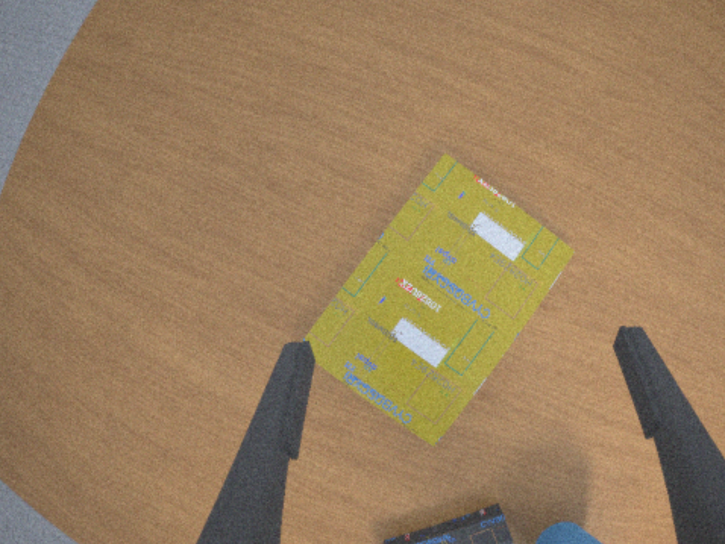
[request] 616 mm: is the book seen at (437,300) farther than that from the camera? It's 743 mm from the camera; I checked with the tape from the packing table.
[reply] yes
